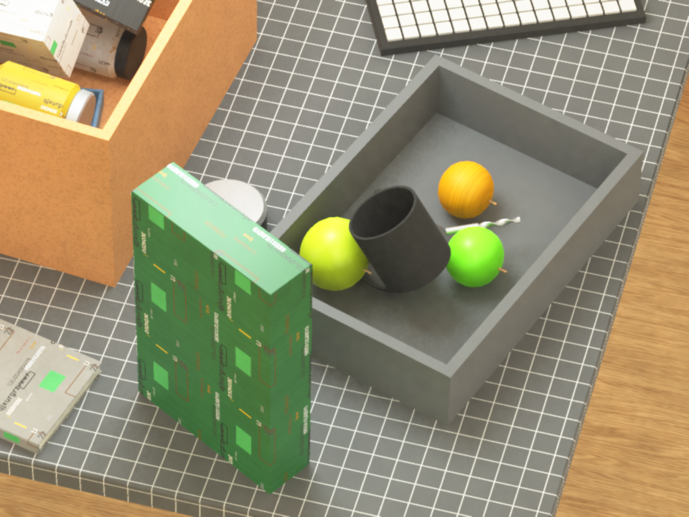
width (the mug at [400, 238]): 0.08 meters
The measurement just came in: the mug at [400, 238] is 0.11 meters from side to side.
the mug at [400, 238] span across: 0.11 meters
